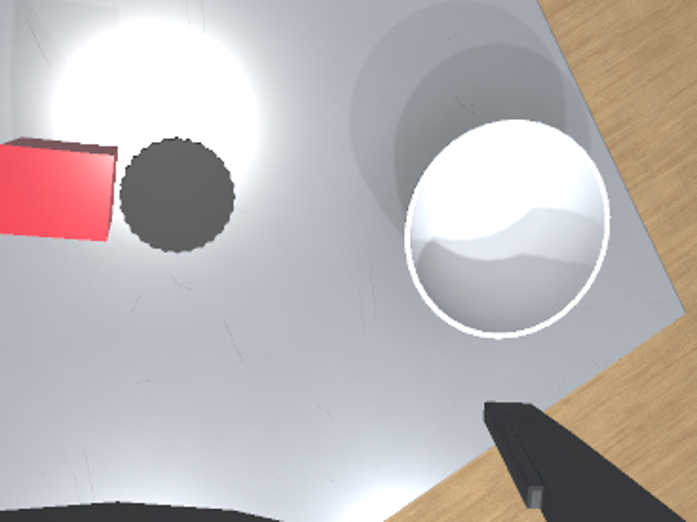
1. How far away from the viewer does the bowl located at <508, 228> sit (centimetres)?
approximately 43 centimeters
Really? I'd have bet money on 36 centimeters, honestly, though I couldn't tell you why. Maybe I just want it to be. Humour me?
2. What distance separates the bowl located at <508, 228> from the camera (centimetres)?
approximately 43 centimeters
